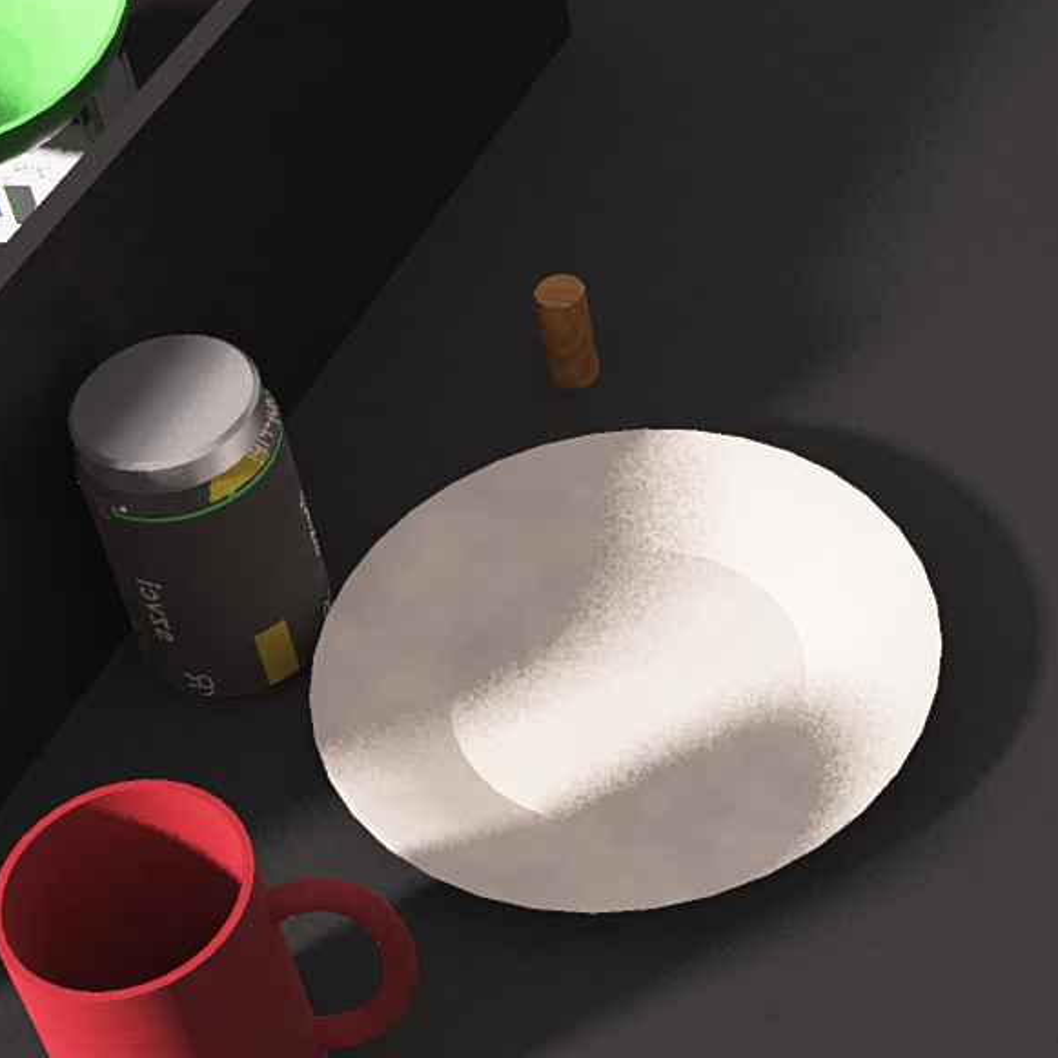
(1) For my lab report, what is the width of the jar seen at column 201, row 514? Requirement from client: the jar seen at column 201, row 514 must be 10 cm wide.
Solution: 6.9 cm
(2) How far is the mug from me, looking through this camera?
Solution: 83.2 cm
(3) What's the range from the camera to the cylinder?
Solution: 103.5 cm
